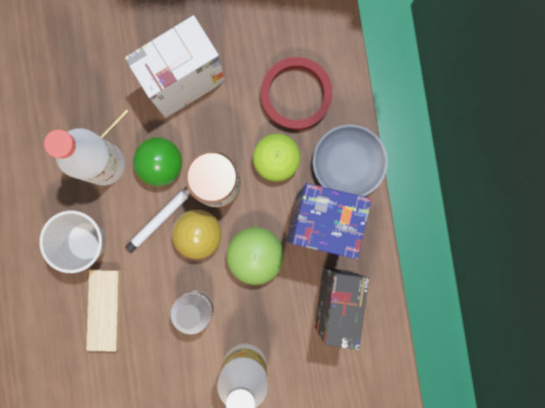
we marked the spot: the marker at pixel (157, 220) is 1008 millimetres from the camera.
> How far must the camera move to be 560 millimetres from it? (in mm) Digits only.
448
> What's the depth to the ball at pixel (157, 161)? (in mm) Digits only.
958
